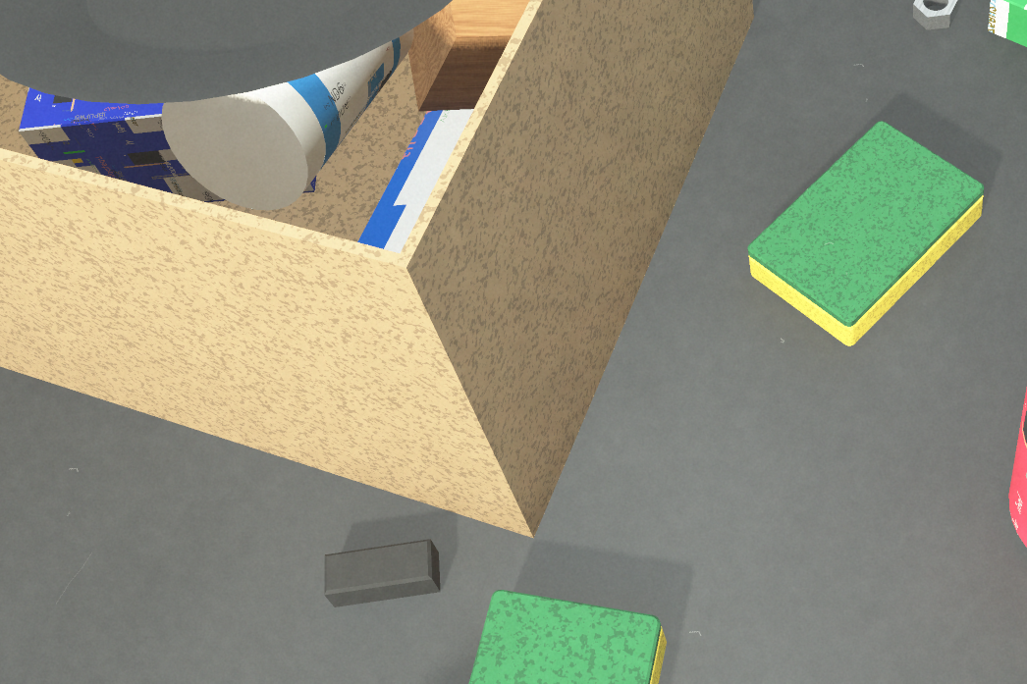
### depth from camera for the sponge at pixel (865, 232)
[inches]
The sponge at pixel (865, 232) has a depth from the camera of 27.6 in.

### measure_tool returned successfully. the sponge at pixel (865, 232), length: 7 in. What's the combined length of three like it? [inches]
Going by the figure you gave, it's 21 in.

